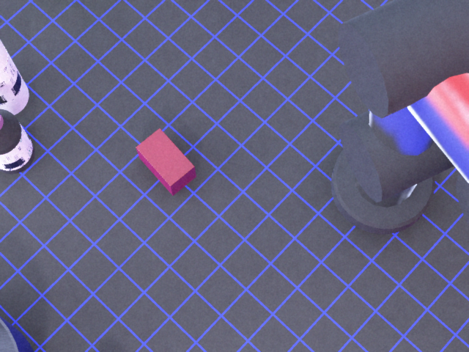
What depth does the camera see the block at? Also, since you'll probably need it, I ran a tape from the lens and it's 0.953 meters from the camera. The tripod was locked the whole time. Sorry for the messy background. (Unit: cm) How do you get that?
Depth = 95.3 cm, as given
There's nothing to calculate: the depth is 95.3 cm.
